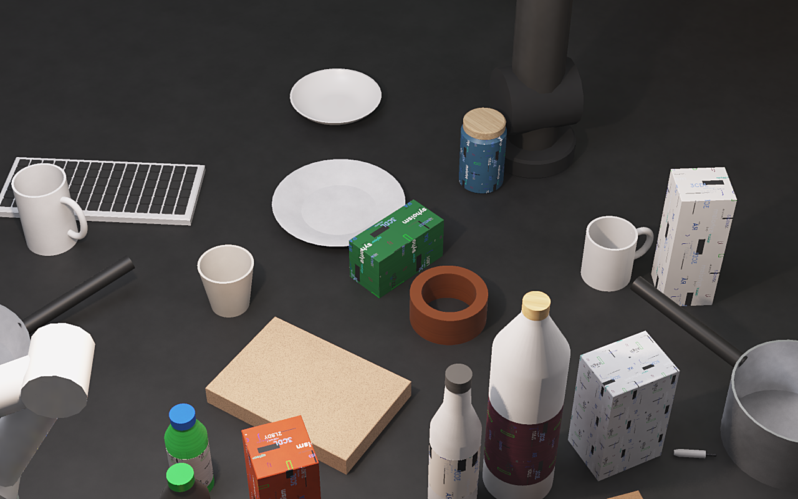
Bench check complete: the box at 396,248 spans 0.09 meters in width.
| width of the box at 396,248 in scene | 0.09 meters |
